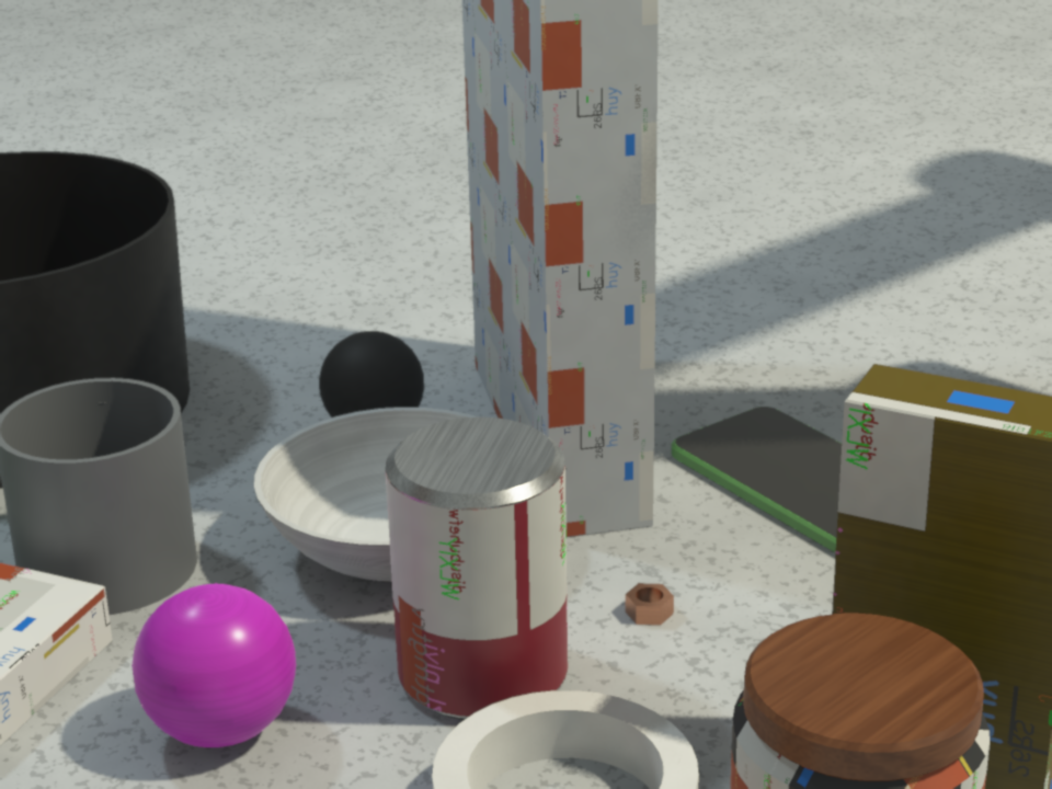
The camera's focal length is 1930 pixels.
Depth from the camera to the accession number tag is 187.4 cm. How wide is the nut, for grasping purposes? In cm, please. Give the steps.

Distance from the camera ≈ 87.3 cm
Edge pixels: (625, 604), (673, 604)
Size in pixels = 673 − 625 = 48 px
Physical size = distance from the camera × size in pixels / focal length = 87.3 × 48 / 1930 = 2.2 cm
